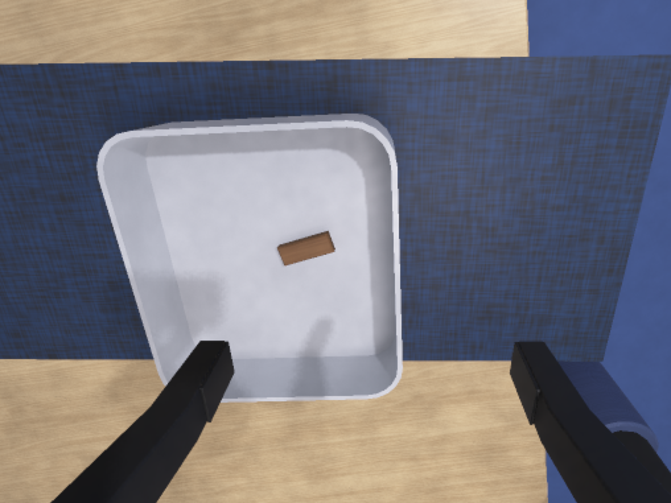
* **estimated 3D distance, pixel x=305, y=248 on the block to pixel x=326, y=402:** 19.3 centimetres
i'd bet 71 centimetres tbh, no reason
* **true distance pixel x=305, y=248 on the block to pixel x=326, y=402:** 19.3 centimetres
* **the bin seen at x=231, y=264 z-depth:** 41.7 centimetres
